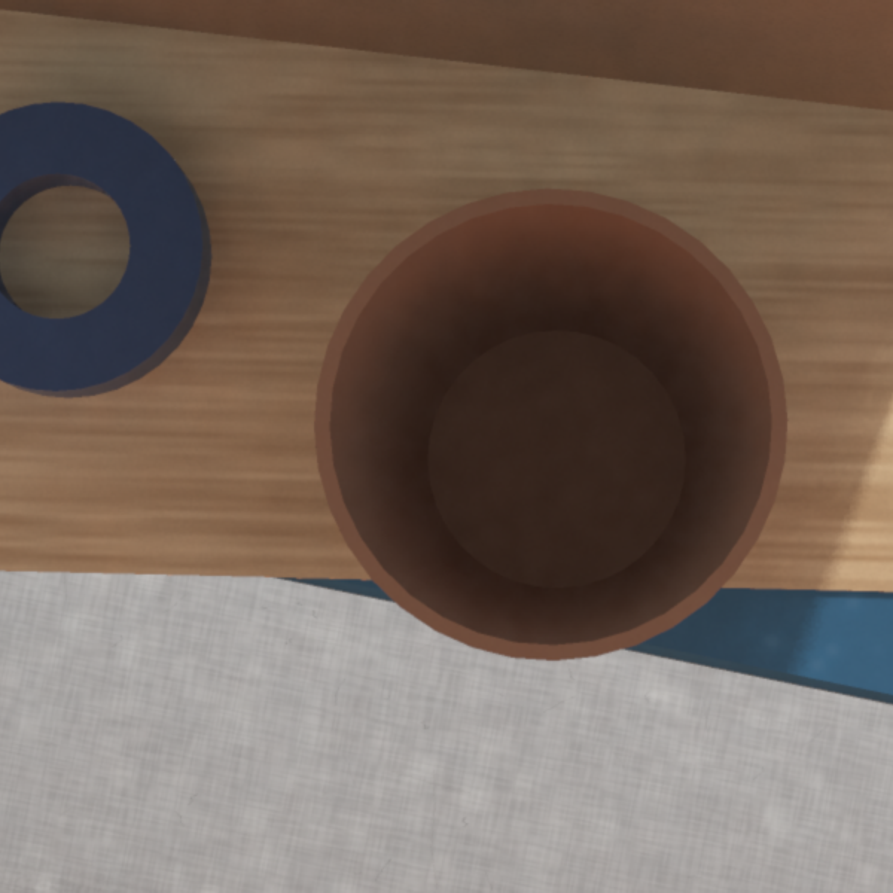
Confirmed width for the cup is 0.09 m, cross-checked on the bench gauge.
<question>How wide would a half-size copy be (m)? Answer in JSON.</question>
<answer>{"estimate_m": 0.045}</answer>
